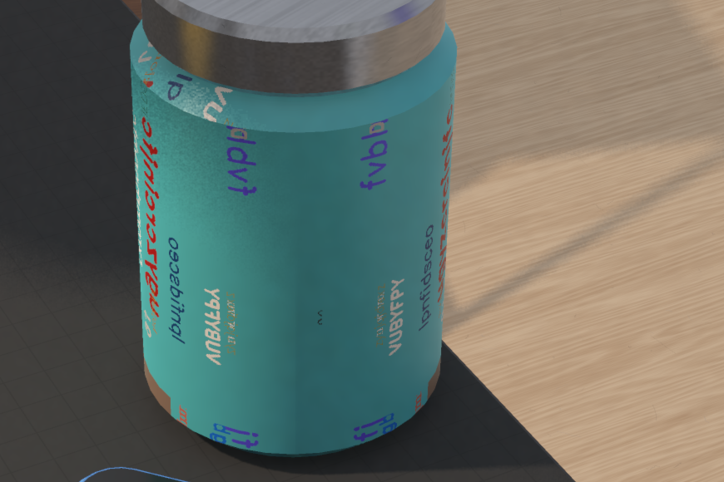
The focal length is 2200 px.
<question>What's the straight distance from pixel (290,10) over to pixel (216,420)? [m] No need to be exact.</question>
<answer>0.1 meters.</answer>
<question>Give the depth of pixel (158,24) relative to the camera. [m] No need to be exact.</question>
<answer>0.42 meters.</answer>
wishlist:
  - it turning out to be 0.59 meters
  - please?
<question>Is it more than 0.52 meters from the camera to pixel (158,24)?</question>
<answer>No.</answer>
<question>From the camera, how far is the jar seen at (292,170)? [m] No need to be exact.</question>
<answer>0.42 meters.</answer>
